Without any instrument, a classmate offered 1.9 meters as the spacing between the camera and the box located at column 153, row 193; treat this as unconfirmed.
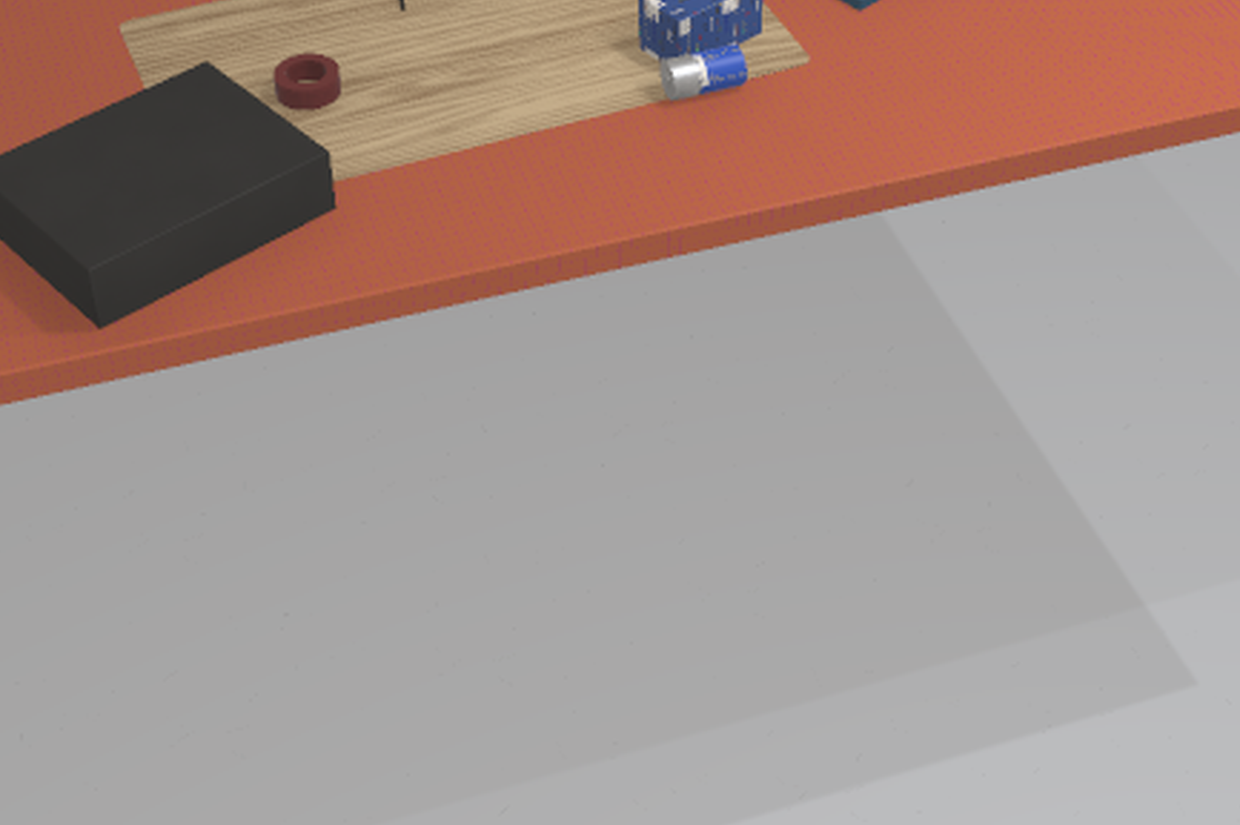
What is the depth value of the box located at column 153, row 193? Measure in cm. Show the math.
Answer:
True size ≈ 20.9 cm
Opposite edges: (21, 255), (288, 122)
Apparent size = √((288 − 21)² + (255 − 122)²) = 298 px
Focal length ≈ 2260 px
Depth = focal length × true size / apparent size = 2260 × 20.9 / 298 = 158.5 cm
